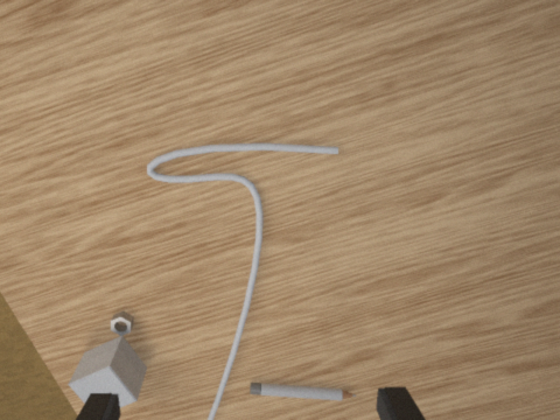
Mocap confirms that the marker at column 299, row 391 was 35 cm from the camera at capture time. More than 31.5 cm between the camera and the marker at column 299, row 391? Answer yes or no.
yes
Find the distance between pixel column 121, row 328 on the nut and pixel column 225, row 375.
around 8.8 cm
